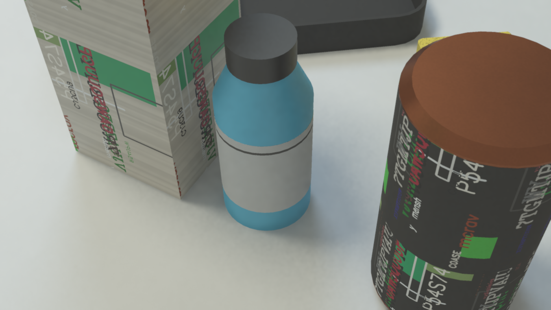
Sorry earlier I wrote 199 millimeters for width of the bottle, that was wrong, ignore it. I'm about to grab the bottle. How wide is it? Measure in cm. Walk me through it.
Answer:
Depth ≈ 30.6 cm
Edge pixels: (215, 121), (313, 121)
Span in the image = 313 − 215 = 98 px
Focal length ≈ 690 px
Actual span = depth × span in the image ÷ focal length = 30.6 × 98 ÷ 690 = 4.3 cm
